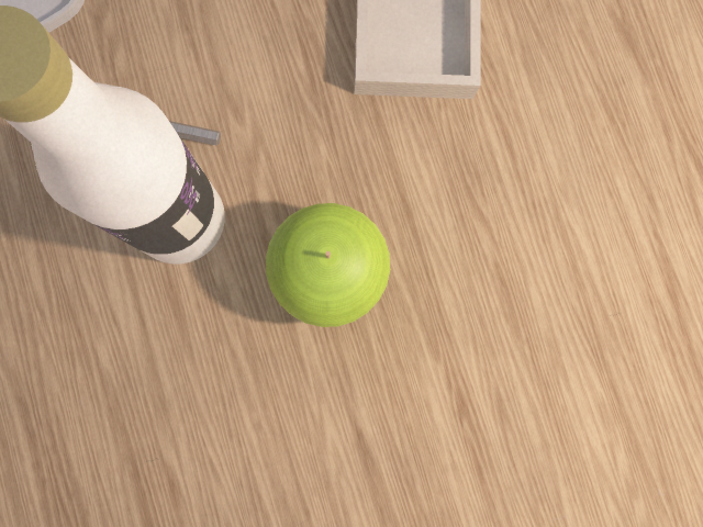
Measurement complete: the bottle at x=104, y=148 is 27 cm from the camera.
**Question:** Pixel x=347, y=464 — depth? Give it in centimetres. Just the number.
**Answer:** 44.2

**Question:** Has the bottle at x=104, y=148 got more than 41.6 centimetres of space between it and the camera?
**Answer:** No

